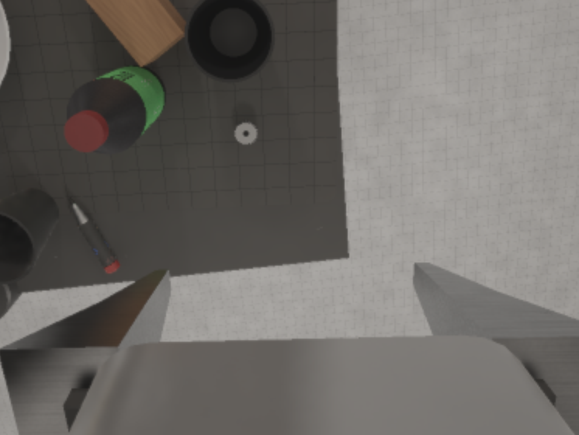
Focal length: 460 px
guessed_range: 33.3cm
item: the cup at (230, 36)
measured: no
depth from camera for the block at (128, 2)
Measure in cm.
38.8cm.

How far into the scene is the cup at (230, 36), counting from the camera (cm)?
46.5cm.

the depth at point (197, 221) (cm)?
55.9cm.

